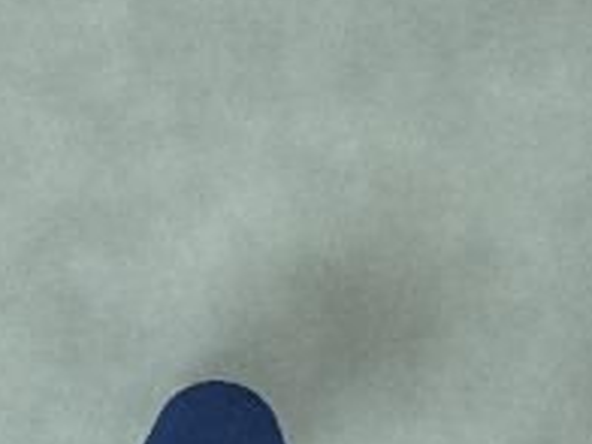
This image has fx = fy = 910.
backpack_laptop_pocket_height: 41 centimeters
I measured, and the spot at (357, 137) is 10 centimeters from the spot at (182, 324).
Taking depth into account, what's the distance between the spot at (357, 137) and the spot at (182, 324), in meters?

You said it's 0.1 meters.

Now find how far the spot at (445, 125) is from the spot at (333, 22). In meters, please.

It comes to 0.056 meters.

